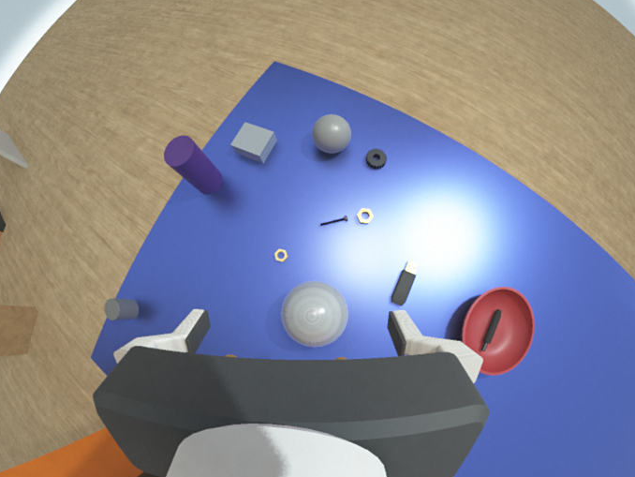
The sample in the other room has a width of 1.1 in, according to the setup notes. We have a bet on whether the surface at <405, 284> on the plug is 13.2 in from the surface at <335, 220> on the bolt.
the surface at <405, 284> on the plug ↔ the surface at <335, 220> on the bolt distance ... 4.2 in
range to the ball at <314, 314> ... 9.9 in
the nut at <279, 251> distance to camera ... 12.8 in
